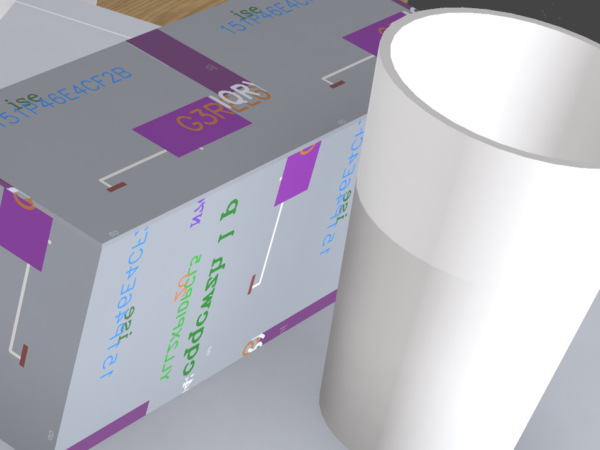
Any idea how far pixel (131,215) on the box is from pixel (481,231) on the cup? Around 8.9cm
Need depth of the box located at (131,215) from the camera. Around 55.1cm
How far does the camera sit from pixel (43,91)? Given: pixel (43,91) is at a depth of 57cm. 57cm
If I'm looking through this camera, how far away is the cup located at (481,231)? Around 53.5cm
